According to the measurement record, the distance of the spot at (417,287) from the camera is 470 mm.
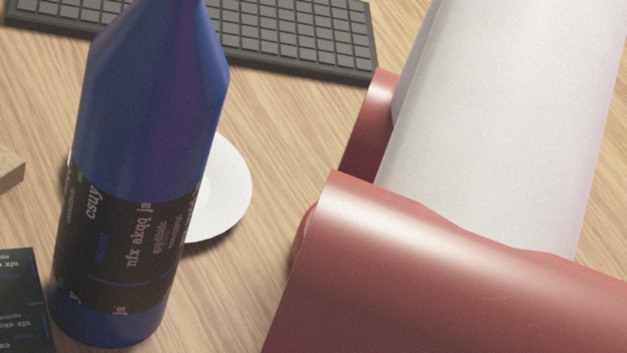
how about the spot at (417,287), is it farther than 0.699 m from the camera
No
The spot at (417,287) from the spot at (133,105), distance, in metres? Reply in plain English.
0.454 m
